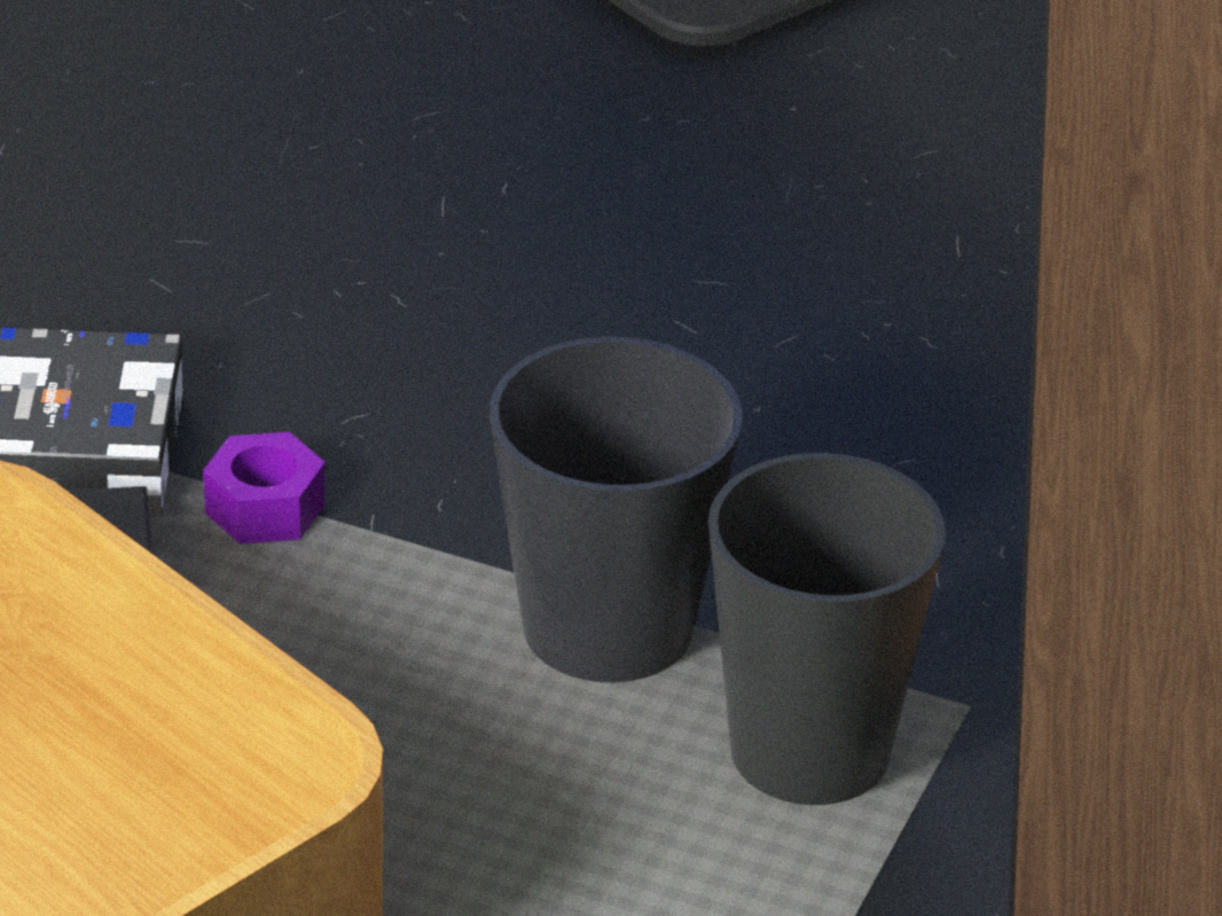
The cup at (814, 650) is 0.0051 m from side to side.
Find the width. About 0.07 m, going by the photo. Is 0.0051 m a typo?
